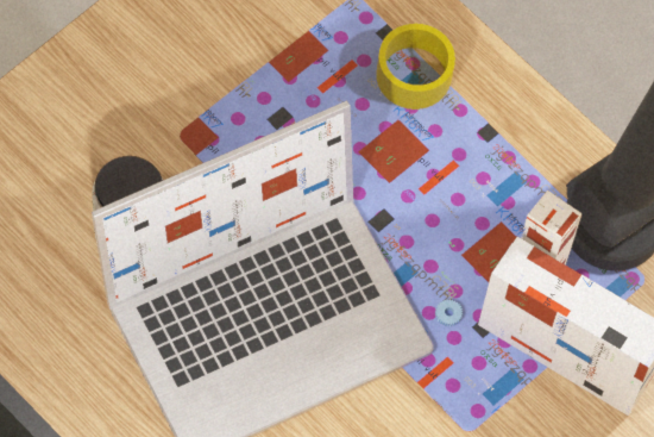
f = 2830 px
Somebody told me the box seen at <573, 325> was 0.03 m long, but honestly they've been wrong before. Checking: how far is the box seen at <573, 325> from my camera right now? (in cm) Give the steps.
Physical span ≈ 21.0 cm
Opposite edges: (491, 276), (653, 374)
Span in the image = sqrt((653 - 491)^2 + (374 - 276)^2) = 189 px
Distance = focal length * physical span / span in the image = 2830 * 21.0 / 189 = 314.4 cm
